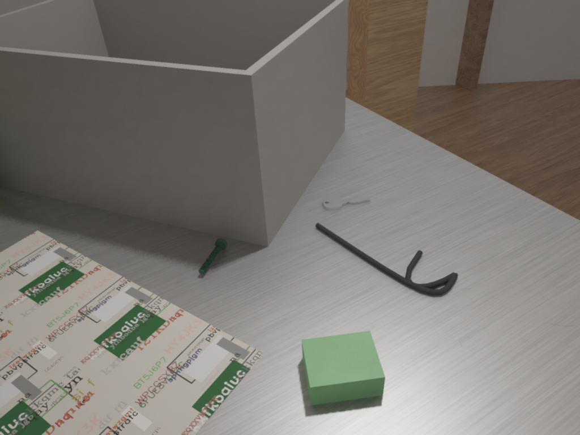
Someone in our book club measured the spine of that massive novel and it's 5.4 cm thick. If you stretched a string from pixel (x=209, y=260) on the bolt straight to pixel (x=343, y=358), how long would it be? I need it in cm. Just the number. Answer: 16.5
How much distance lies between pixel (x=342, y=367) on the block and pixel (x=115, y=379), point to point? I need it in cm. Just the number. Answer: 16.6
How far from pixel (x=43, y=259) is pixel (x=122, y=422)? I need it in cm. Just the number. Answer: 21.2
